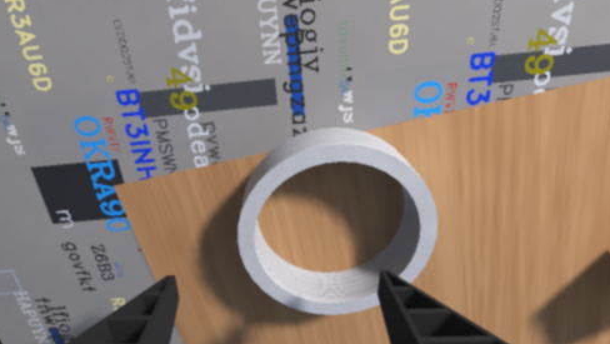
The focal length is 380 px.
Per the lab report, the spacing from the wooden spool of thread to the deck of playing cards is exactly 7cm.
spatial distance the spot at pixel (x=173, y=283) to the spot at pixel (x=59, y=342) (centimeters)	15
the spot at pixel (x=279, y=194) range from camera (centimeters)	19
